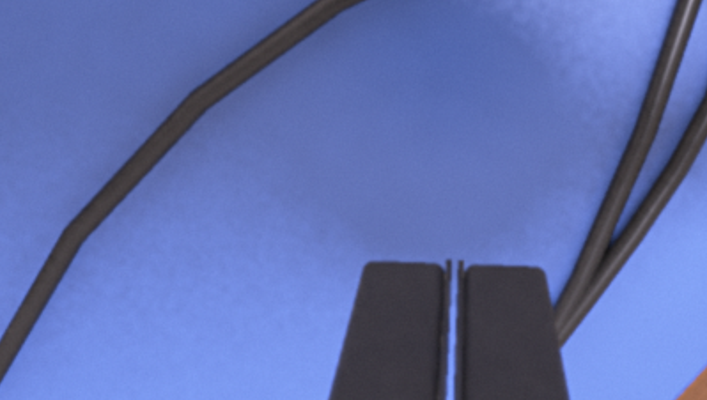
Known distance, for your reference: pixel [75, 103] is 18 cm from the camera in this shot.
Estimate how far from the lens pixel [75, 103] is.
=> 18 cm.
